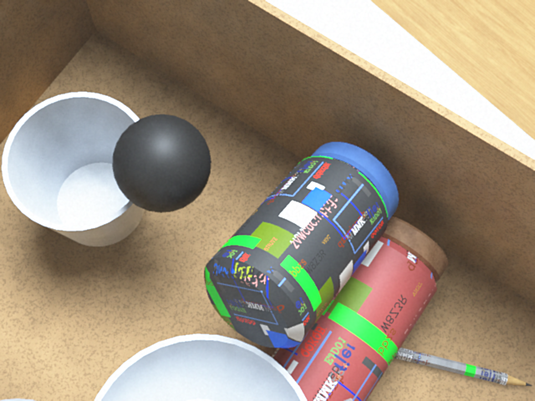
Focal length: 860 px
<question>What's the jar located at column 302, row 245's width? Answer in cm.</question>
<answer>approx. 6.4 cm</answer>
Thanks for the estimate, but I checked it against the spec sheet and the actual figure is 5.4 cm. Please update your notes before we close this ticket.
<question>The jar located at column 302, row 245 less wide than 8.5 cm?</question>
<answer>yes</answer>
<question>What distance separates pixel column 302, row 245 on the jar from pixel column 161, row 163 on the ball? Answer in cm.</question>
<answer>approx. 7.5 cm</answer>
